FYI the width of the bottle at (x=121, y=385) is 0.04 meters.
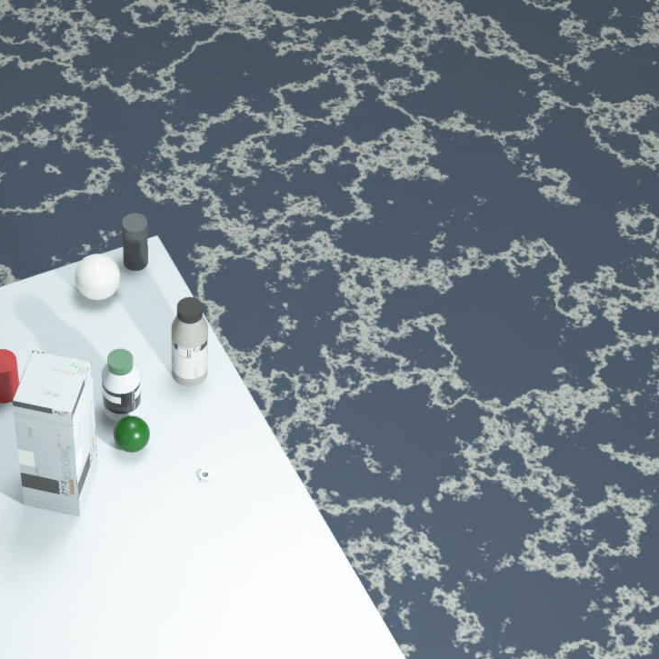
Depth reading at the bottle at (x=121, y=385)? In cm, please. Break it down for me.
True span = 4.0 cm, as given
Edges: (102, 384), (140, 384)
Apparent span = 140 - 102 = 38 px
Focal length: about 1930 px
Distance = focal length * true span / apparent span = 1930 * 4.0 / 38 = 203.2 cm
